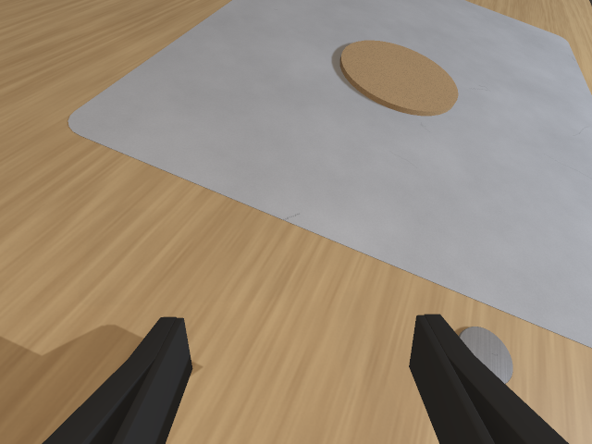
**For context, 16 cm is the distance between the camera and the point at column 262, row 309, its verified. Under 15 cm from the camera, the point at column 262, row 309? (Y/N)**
N

